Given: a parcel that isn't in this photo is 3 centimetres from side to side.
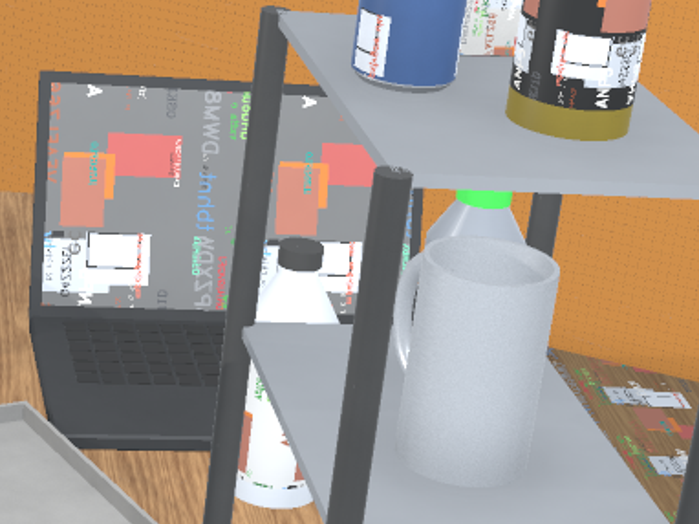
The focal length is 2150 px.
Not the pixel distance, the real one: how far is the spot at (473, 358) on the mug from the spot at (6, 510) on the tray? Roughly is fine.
45 centimetres.
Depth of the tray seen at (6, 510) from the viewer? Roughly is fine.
139 centimetres.
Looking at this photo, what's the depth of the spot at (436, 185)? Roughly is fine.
95 centimetres.
